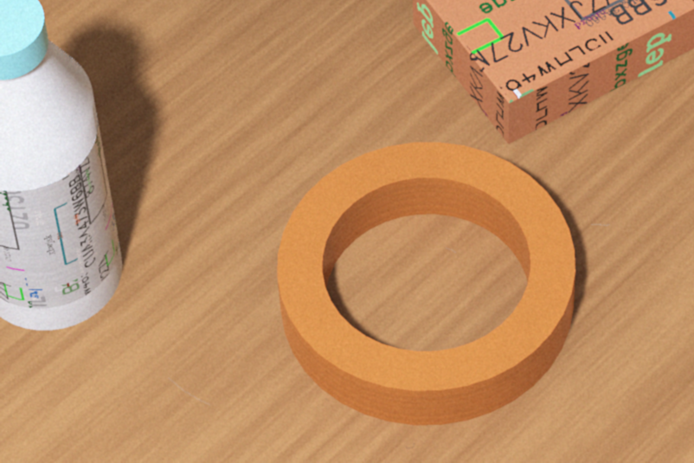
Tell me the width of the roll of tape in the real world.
Around 11 centimeters, I'd say.
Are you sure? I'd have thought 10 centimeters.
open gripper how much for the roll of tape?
11 centimeters
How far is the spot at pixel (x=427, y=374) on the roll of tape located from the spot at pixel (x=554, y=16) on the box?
They're about 17 centimeters apart.
